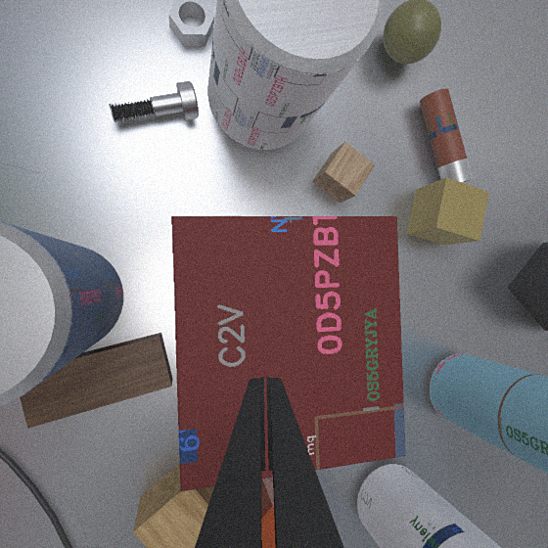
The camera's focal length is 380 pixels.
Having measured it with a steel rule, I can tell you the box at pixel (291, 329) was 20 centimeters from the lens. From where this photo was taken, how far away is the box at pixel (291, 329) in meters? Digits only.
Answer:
0.2
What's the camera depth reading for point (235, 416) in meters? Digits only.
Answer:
0.193
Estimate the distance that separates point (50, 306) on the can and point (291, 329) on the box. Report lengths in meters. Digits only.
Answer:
0.113
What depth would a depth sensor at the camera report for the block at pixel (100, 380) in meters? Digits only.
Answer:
0.224
